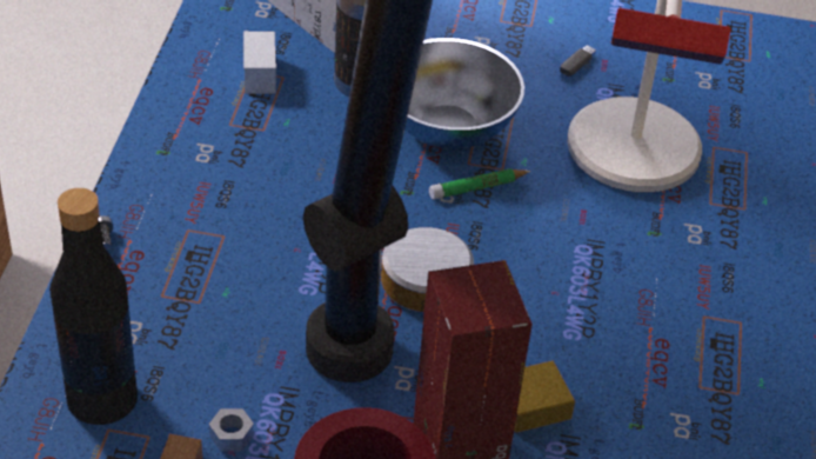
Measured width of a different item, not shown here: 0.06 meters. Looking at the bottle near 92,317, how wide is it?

0.06 meters

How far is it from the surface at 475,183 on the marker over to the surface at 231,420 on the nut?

0.38 meters

